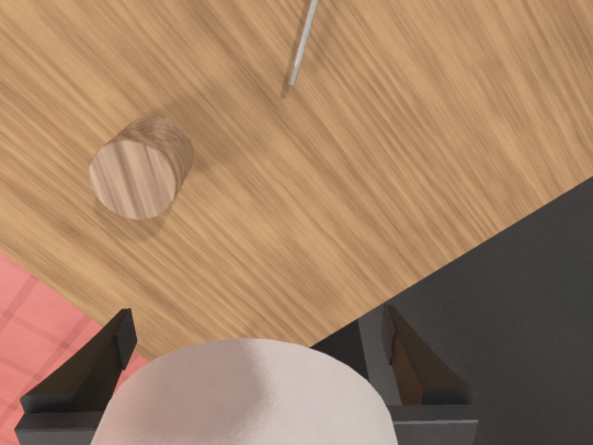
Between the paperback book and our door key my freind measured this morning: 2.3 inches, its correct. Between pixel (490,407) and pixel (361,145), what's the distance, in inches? The segment joining pixel (490,407) and pixel (361,145) has a length of 61.1 inches.
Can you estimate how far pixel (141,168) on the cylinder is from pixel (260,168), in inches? The straight-line distance between pixel (141,168) on the cylinder and pixel (260,168) is 3.1 inches.
